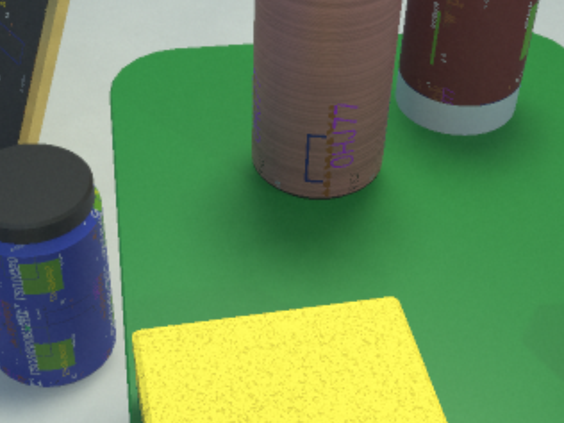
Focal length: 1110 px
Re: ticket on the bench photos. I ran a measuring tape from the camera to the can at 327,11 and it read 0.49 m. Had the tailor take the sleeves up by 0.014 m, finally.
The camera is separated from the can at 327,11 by 0.49 m.
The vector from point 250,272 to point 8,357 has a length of 0.4 m.
